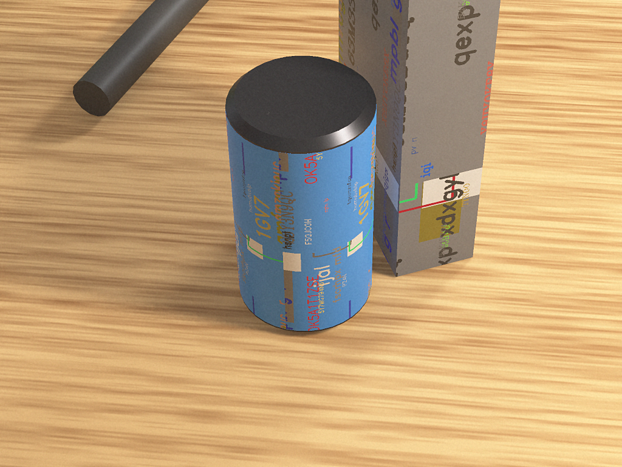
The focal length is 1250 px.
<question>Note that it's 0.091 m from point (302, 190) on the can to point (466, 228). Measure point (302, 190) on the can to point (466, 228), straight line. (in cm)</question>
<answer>9.1</answer>
